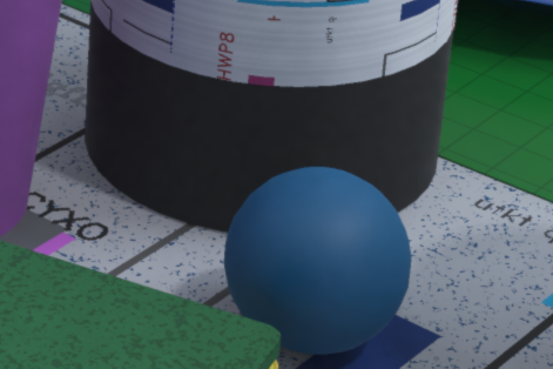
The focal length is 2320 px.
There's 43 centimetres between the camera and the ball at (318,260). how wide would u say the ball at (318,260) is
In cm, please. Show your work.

Depth = 43.0 cm (your figure)
Endpoints: (245, 202), (392, 317)
Span in pixels = sqrt((392 - 245)^2 + (317 - 202)^2) = 187 px
Physical span = depth * span in pixels / focal length = 43.0 * 187 / 2320 = 3.5 cm
